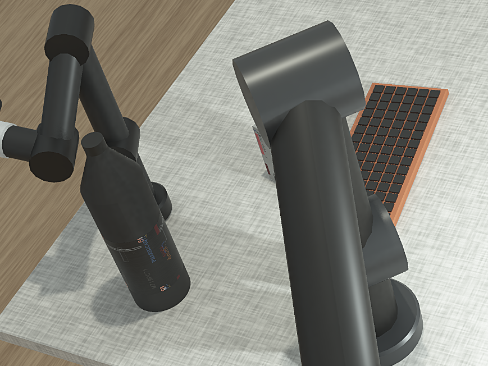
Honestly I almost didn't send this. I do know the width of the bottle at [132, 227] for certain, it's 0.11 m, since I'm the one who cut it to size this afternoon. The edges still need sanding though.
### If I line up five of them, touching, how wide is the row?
0.55 m.

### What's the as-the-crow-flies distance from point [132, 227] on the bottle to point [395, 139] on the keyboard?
0.59 m.

